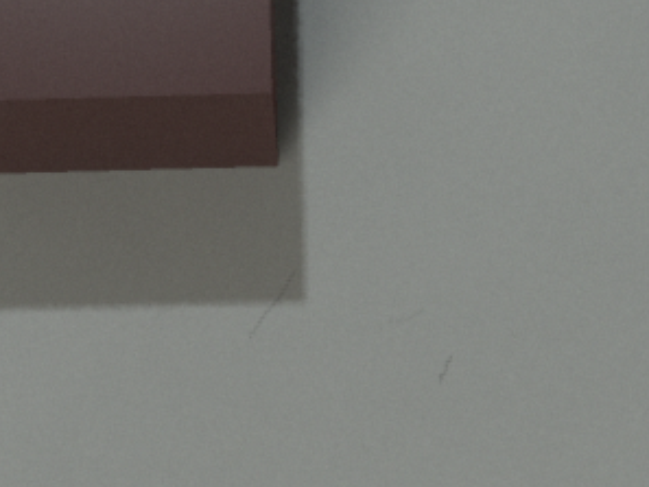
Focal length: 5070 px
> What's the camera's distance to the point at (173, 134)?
56.3cm
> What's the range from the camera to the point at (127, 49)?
54.6cm
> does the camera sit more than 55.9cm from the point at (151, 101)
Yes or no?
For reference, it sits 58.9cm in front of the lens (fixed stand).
yes
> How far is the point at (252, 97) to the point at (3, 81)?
2.9cm
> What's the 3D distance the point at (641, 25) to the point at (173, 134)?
6.3cm
